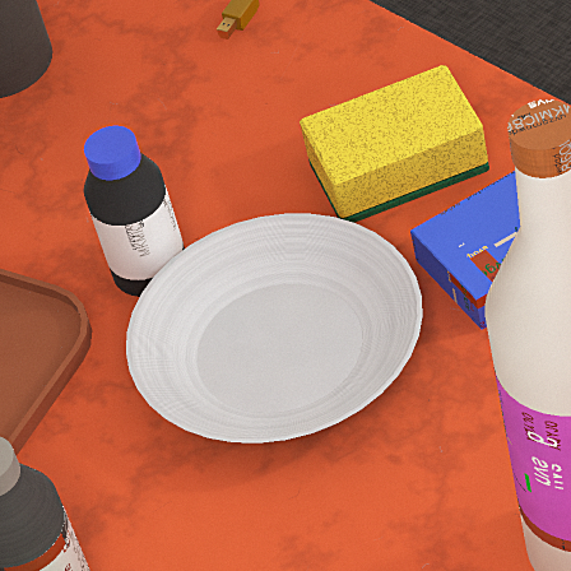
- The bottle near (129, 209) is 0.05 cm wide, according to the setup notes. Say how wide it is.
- About 0.05 m, going by the photo. Is 0.05 cm a typo?
